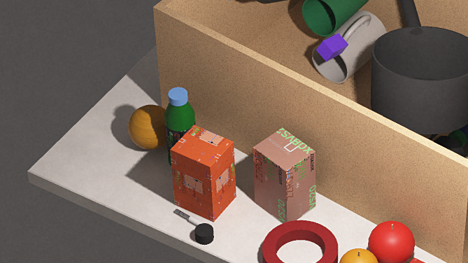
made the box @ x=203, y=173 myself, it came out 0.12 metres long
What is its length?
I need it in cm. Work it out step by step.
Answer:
Real size ≈ 12.0 cm (your figure)
There's nothing to calculate: the length is 12.0 cm.
